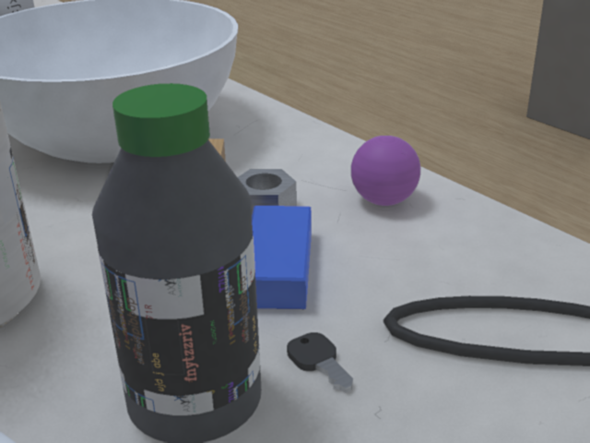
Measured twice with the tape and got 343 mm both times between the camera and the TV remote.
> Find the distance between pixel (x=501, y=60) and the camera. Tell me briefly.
Close to 2566 mm.
